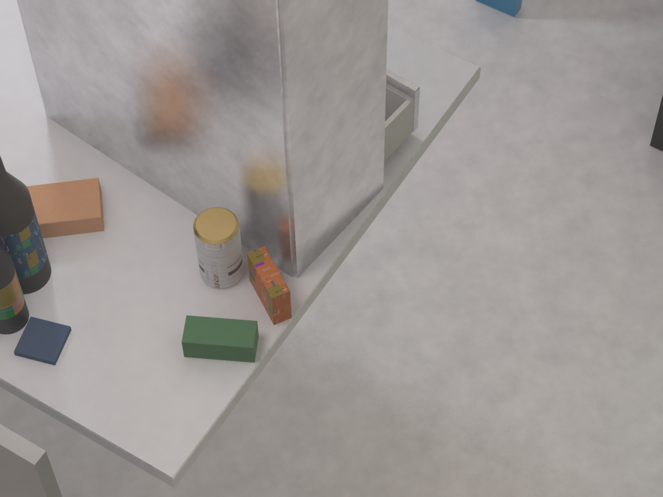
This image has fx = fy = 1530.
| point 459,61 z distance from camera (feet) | 8.3 |
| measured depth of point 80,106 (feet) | 7.7 |
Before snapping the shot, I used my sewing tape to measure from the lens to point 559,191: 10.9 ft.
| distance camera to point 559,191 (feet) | 10.9 |
